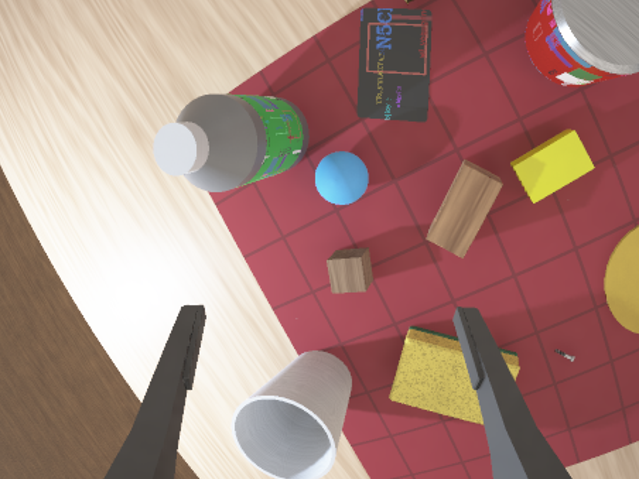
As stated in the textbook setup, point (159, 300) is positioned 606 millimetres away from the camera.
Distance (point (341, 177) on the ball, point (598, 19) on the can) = 263 millimetres
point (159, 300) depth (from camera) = 606 millimetres
